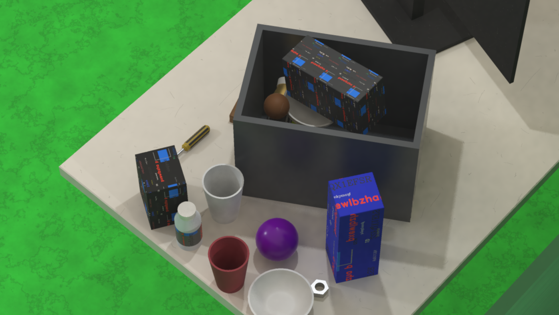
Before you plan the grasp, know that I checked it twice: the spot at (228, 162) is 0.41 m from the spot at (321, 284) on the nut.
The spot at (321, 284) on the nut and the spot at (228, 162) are 0.41 m apart.
